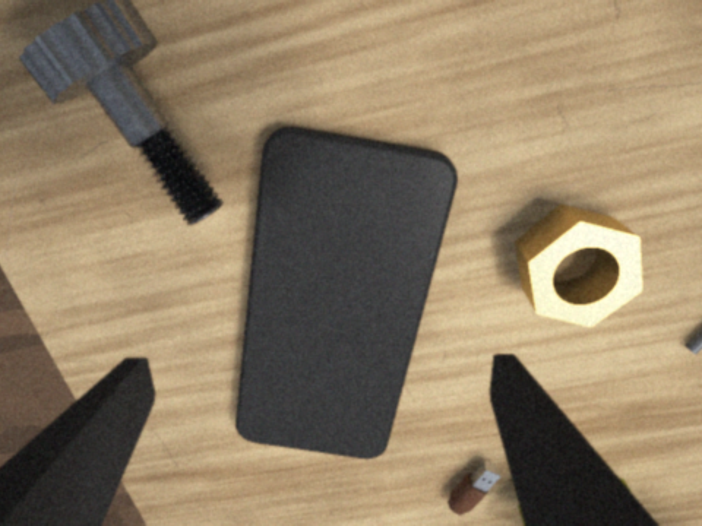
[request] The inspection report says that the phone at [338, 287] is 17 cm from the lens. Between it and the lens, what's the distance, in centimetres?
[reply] 17
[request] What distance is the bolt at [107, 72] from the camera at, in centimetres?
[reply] 12.9
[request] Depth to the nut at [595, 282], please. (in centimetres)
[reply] 16.6
